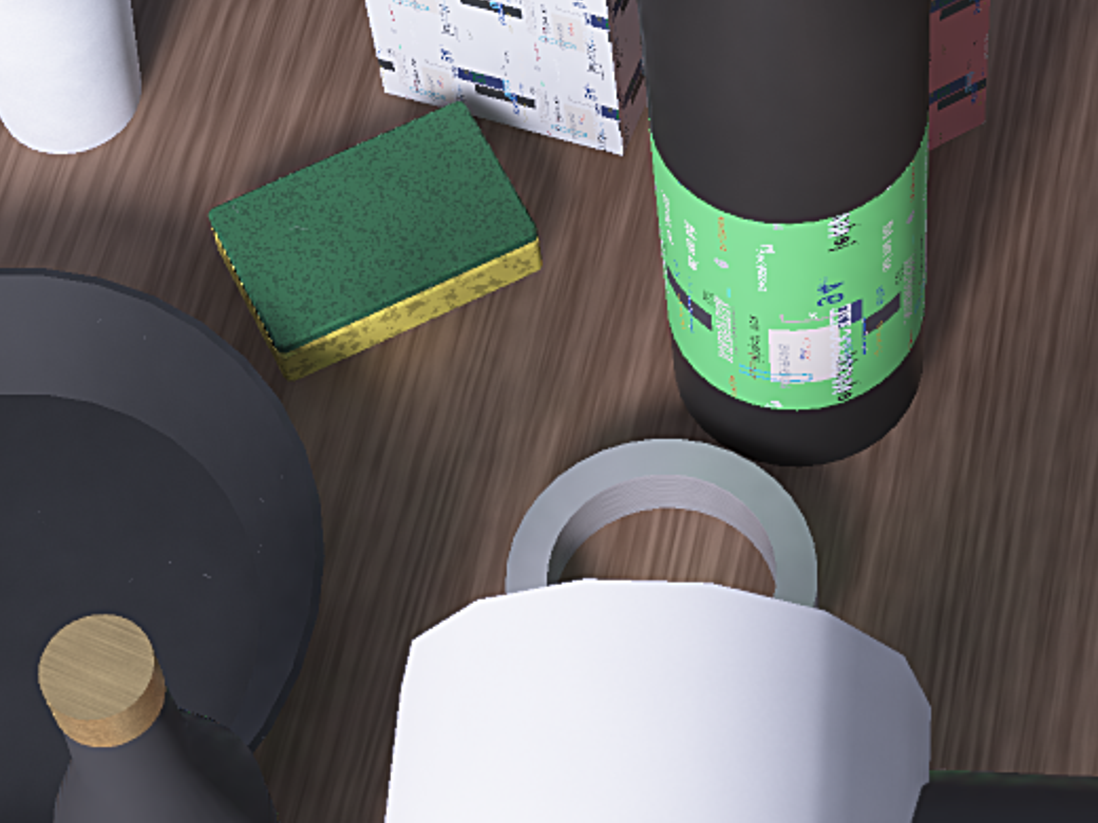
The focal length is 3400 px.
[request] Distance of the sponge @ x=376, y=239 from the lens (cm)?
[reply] 119.7
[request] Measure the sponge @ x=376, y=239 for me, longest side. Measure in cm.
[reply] 10.3
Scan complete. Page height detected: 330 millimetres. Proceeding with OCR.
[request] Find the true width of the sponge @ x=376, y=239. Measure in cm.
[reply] 6.9
